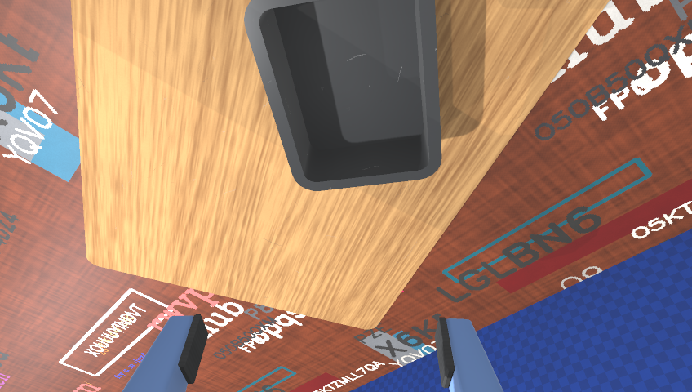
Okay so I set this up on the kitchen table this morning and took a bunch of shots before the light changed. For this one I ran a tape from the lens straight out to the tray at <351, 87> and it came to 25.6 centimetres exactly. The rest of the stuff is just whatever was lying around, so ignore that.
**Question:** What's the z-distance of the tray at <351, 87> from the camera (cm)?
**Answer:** 25.6 centimetres

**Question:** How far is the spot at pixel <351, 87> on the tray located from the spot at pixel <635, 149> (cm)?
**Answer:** Roughly 18.9 centimetres

